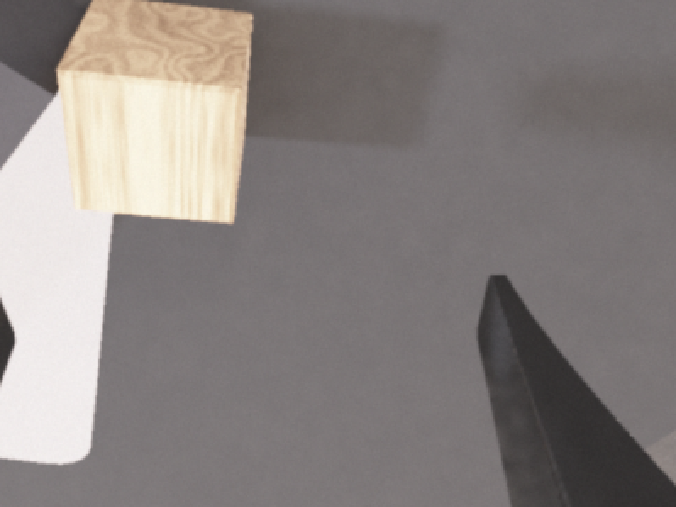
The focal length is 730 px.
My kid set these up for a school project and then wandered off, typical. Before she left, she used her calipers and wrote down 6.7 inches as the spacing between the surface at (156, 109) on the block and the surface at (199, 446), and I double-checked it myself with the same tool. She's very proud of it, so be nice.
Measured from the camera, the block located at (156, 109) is 5.2 inches away.
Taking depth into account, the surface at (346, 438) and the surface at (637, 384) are 4.1 inches apart.
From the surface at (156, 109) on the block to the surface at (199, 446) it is 6.7 inches.
